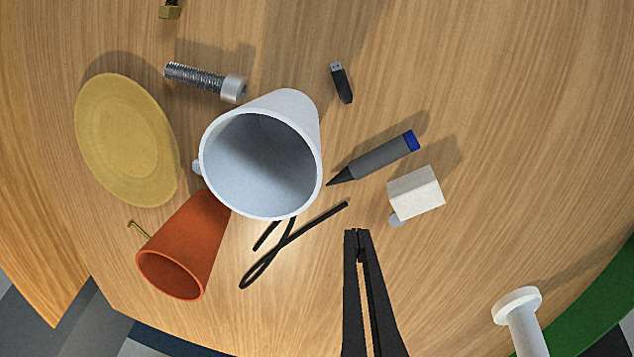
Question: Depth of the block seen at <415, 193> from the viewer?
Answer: About 23 centimeters from the camera.

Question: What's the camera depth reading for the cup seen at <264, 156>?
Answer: Looks like 22.9 centimeters.

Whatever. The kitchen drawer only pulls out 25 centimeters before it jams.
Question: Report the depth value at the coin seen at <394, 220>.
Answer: 28.2 centimeters, roughly.

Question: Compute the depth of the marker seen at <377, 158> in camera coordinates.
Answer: I'd estimate 23 centimeters.

